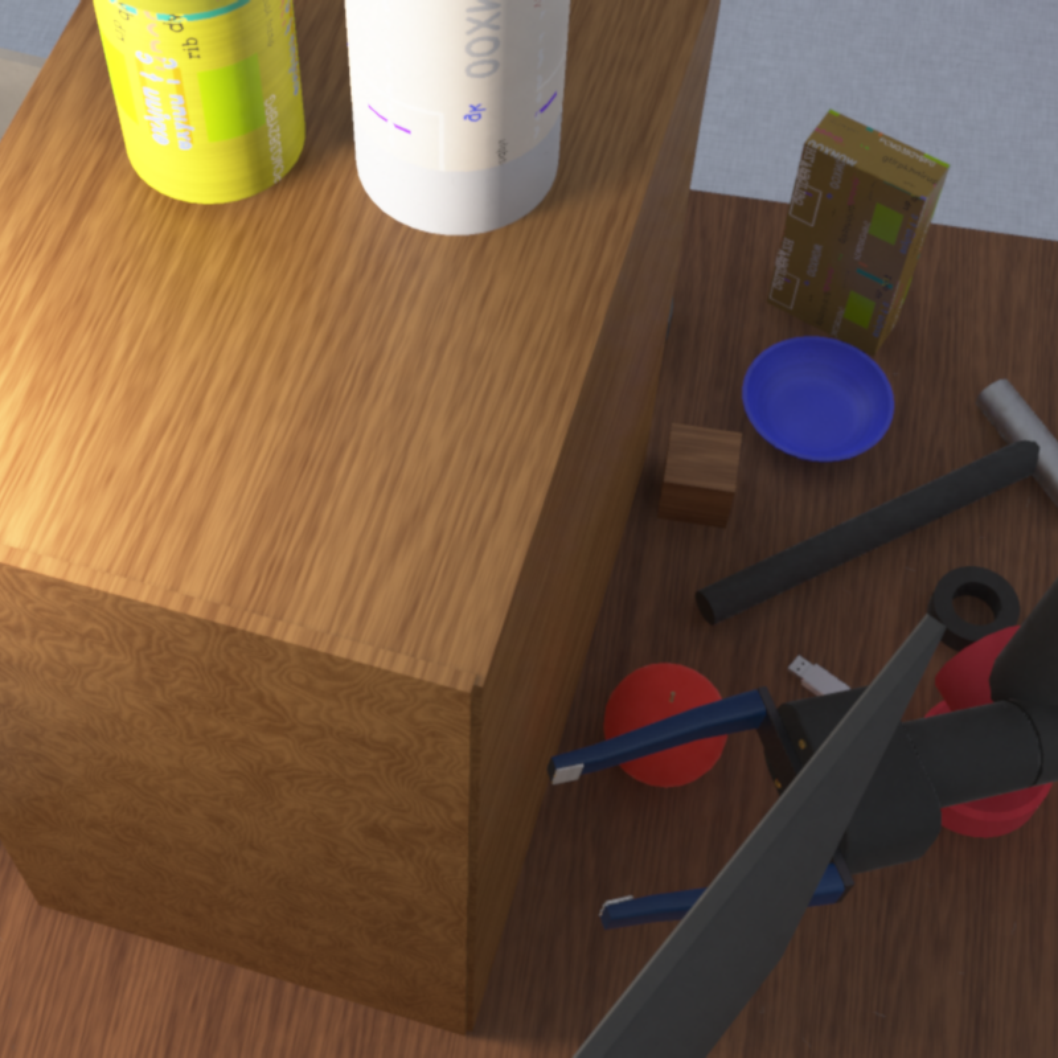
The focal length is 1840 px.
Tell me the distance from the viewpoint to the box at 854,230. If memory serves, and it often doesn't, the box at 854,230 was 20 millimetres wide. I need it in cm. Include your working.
Physical span ≈ 9.3 cm
Edges: (789, 211), (918, 255)
Apparent span = √((918 - 789)² + (255 - 211)²) = 136 px
Depth = focal length × physical span / apparent span = 1840 × 9.3 / 136 = 125.8 cm
